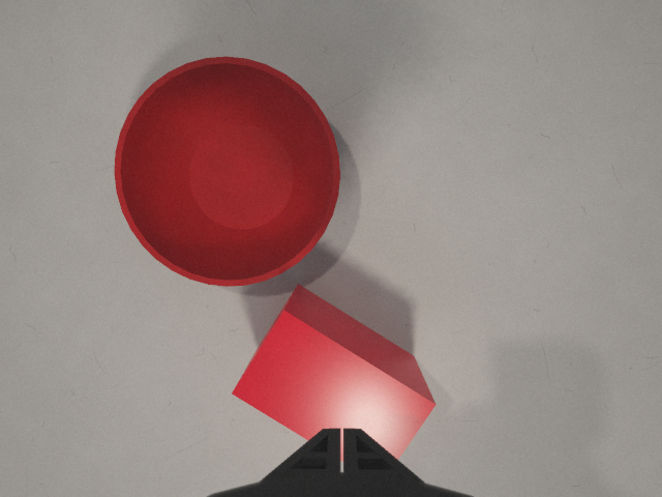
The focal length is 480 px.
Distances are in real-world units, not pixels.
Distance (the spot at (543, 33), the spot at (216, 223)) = 20 centimeters
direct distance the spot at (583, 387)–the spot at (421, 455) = 10 centimeters
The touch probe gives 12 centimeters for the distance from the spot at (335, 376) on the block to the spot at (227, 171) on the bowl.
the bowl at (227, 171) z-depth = 25 centimeters
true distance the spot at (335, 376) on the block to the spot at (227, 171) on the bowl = 12 centimeters
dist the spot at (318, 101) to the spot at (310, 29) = 4 centimeters
